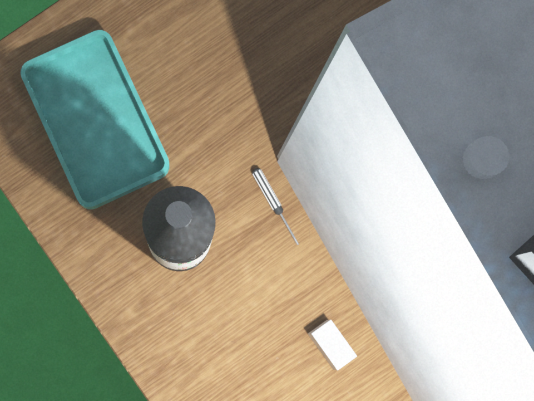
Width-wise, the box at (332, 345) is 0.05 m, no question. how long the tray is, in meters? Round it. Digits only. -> 0.32
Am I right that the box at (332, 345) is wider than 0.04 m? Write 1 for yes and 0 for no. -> 1
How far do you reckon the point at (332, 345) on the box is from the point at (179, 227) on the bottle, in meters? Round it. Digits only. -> 0.5
